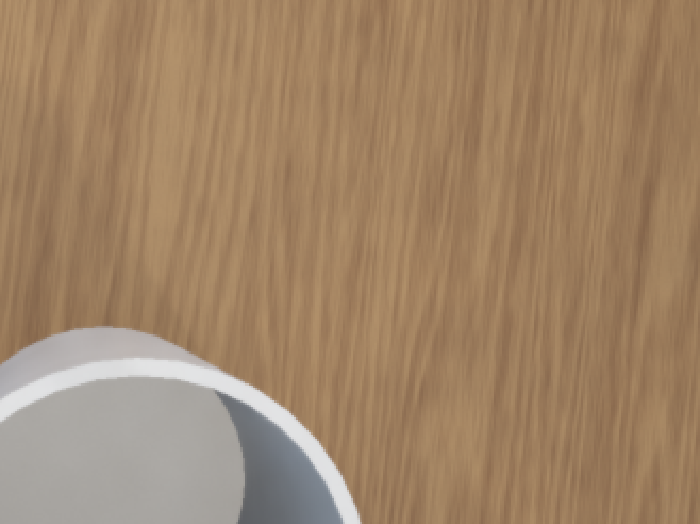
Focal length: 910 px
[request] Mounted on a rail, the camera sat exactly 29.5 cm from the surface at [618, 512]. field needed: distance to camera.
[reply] 29.5 cm
